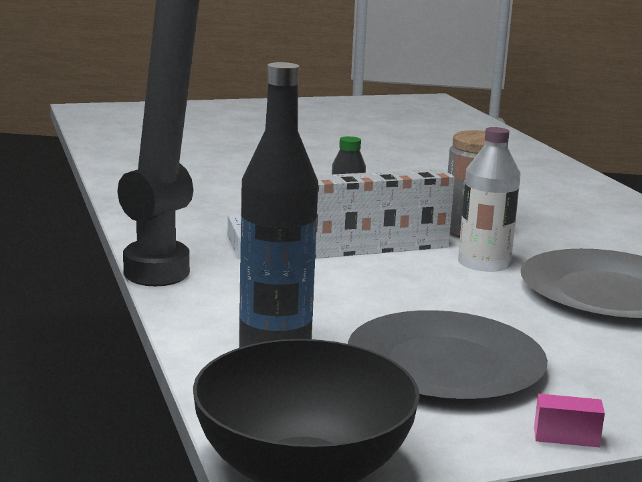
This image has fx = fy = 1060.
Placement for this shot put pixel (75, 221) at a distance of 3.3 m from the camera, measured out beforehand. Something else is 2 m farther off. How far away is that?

Going by the figure you gave, it's 5.3 m.

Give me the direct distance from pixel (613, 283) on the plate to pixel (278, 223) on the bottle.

I get 0.503 m.

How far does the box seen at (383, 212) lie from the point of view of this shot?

That's 1.368 m.

